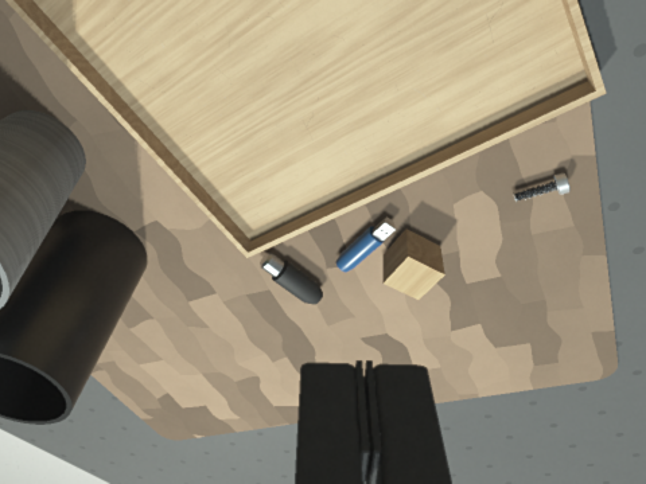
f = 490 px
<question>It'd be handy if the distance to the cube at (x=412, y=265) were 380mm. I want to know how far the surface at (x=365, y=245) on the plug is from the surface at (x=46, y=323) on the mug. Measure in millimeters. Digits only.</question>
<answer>184</answer>
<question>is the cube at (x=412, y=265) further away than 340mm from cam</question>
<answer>no</answer>
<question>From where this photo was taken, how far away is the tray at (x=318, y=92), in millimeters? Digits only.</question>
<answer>254</answer>
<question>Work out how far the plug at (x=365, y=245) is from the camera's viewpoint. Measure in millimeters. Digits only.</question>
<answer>306</answer>
